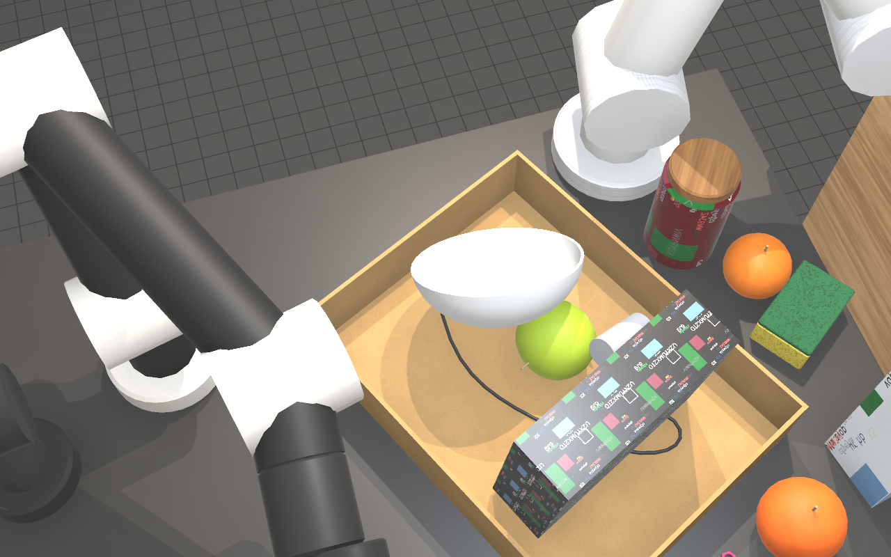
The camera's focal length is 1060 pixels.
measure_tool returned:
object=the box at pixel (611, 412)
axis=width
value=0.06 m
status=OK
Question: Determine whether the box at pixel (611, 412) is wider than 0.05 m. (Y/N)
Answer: Y

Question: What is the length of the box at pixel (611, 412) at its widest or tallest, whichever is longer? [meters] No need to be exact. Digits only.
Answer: 0.22

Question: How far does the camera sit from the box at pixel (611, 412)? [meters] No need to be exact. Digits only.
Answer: 0.75

